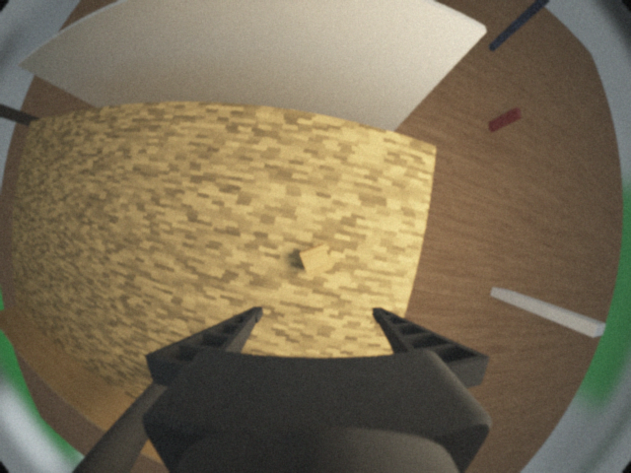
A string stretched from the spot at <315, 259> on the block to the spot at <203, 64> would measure 71 cm.
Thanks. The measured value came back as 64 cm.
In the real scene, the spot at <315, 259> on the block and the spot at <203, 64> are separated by 64 cm, point to point.
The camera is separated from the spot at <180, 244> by 43 cm.
